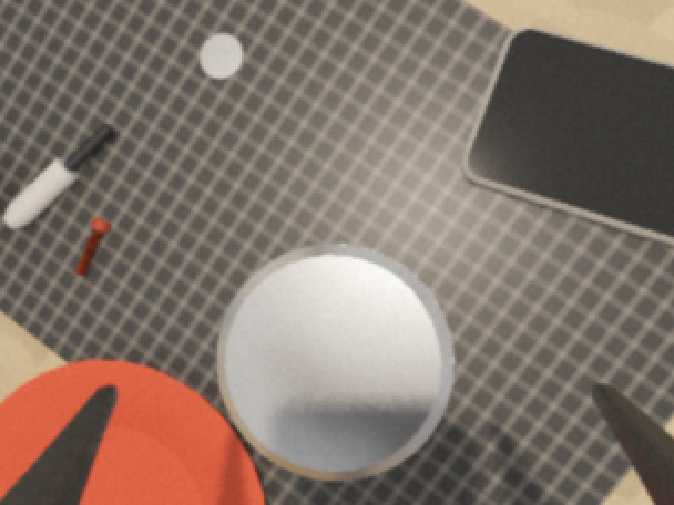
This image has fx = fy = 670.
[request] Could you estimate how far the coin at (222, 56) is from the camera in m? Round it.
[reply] 0.32
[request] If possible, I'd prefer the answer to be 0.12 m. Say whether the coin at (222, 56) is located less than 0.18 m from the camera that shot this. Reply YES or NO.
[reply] NO
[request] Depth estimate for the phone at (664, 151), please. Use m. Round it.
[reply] 0.29
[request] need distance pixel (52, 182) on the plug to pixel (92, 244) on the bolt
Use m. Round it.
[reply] 0.04
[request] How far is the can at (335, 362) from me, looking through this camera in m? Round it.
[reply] 0.2
